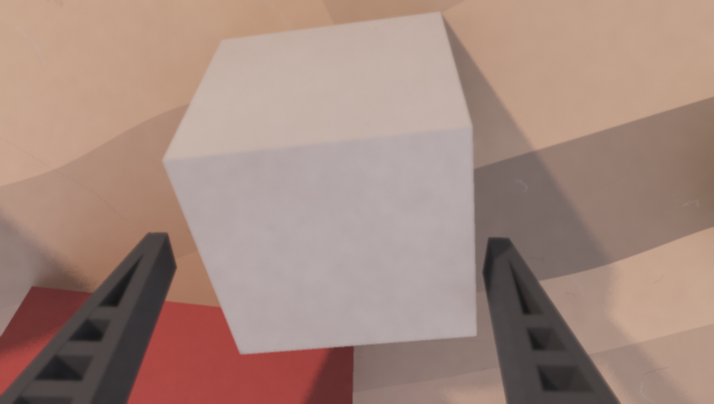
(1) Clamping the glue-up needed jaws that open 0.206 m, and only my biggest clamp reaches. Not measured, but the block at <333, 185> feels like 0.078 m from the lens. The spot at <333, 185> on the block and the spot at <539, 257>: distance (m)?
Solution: ~0.104 m
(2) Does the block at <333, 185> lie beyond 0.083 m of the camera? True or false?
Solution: true
